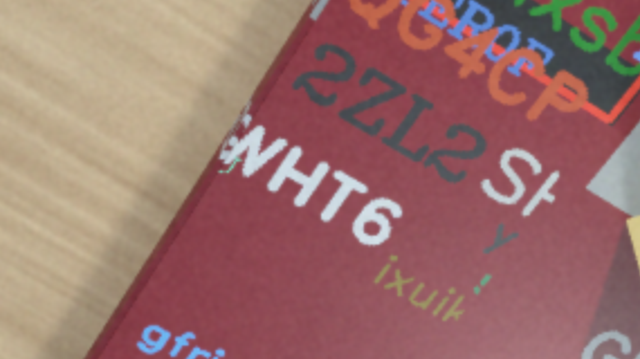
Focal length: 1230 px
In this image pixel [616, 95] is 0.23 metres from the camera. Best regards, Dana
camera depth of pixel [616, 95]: 0.23 metres
